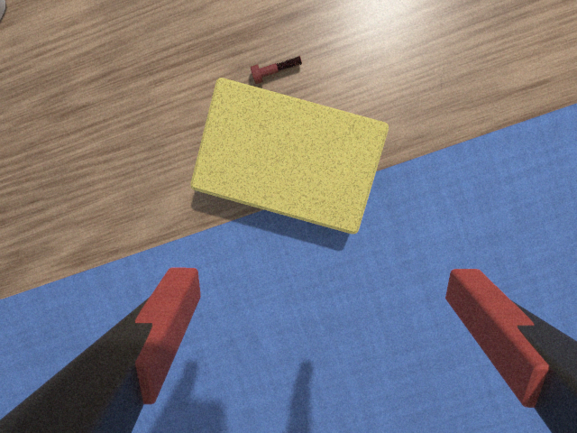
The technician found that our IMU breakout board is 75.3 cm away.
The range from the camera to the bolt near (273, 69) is 22.3 cm.
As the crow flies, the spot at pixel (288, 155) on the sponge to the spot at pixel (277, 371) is 15.6 cm.
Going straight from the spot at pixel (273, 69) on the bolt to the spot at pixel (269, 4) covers 4.6 cm.
